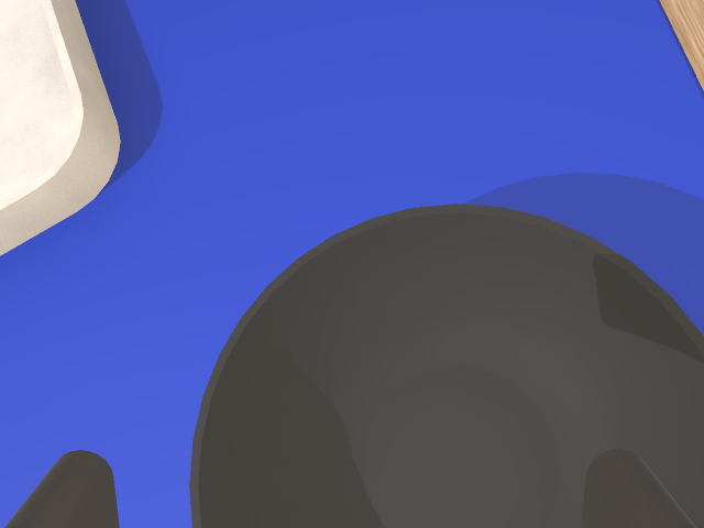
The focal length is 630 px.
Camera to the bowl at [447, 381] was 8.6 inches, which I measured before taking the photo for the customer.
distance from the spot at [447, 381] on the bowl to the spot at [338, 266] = 2.2 inches.
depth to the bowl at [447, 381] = 8.6 inches.
